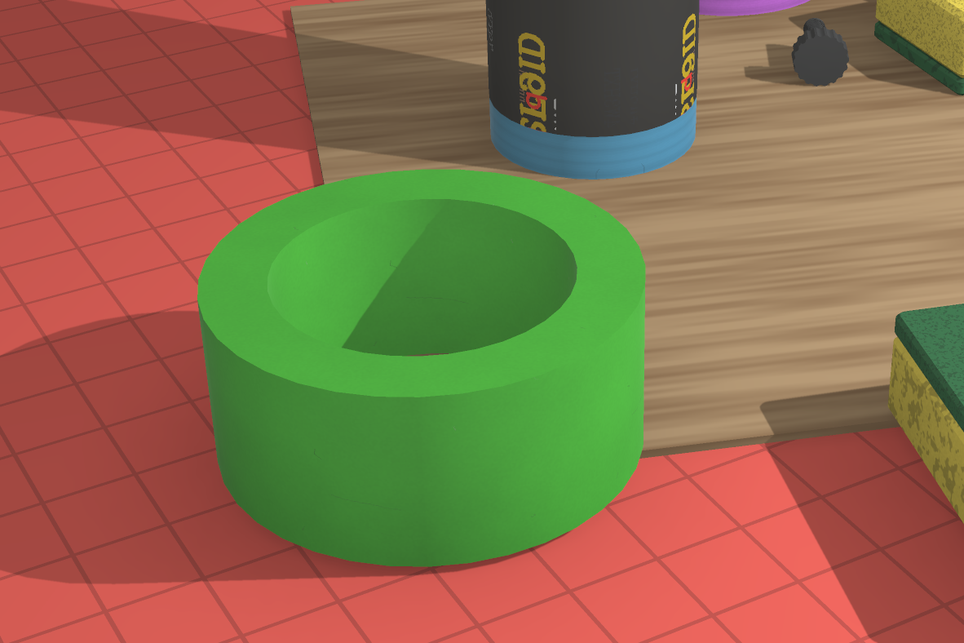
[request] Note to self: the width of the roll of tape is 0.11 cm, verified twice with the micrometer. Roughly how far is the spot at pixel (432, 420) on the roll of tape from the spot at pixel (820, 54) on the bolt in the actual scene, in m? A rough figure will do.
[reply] approximately 0.29 metres
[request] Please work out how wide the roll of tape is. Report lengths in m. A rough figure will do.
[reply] About 0.11 metres, going by the photo. Is 0.11 cm a typo?
